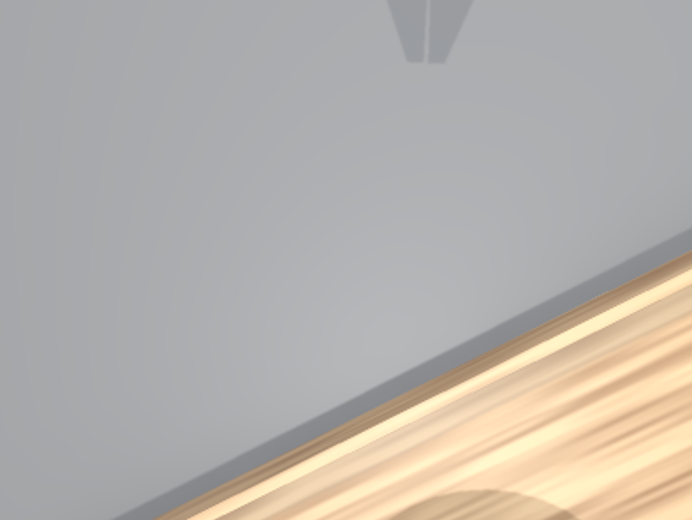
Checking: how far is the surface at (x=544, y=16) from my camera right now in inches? 8.4 inches
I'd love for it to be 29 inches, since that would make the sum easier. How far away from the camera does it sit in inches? 8.4 inches
